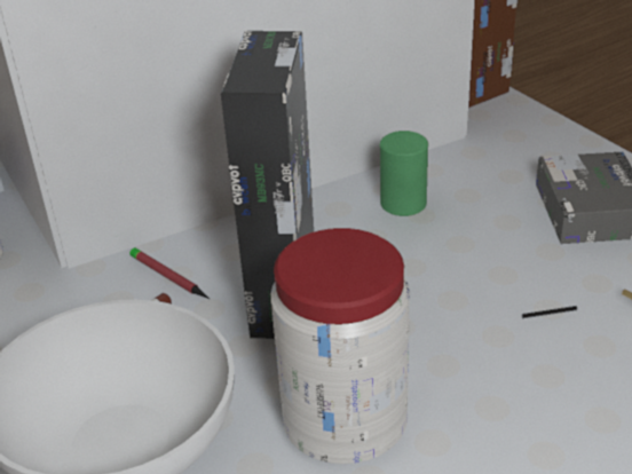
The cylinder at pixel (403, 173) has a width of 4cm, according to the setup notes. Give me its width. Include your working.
Physical size = 4.0 cm (from the question)
Answer: 4.0 cm
